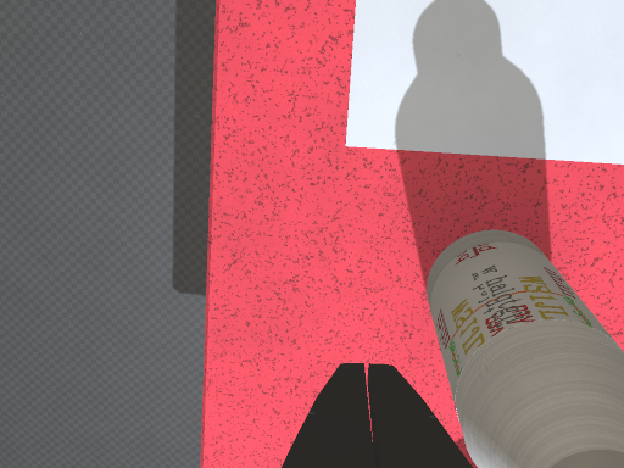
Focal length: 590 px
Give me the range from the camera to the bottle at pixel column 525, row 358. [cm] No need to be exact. 17 centimetres.
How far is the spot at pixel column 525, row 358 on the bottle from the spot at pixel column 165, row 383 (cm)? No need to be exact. 104 centimetres.
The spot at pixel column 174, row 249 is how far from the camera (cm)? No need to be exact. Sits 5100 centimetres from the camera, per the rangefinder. It looks closer to 102 centimetres, so I'd double-check that 5100 centimetres.
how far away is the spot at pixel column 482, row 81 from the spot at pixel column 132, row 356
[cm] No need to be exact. 100 centimetres.
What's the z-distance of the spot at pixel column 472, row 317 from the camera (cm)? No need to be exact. 20 centimetres.
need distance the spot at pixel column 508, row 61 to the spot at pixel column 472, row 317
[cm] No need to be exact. 10 centimetres.
